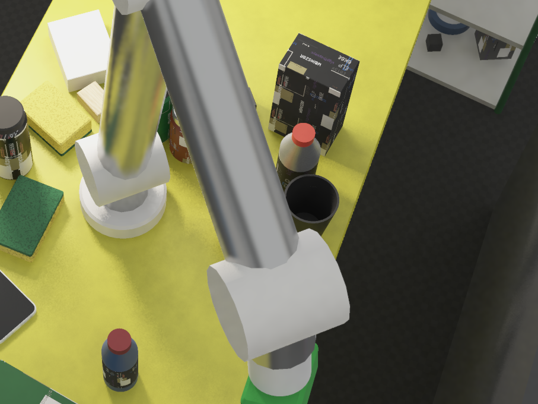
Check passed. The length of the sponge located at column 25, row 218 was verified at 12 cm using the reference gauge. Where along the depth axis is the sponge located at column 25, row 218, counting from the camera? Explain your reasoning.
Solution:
True size = 12.0 cm (given)
Opposite edges: (7, 252), (43, 184)
Size in pixels = √((43 − 7)² + (252 − 184)²) = 77 px
Focal length ≈ 1300 px
Depth = focal length × true size / size in pixels = 1300 × 12.0 / 77 = 202.6 cm
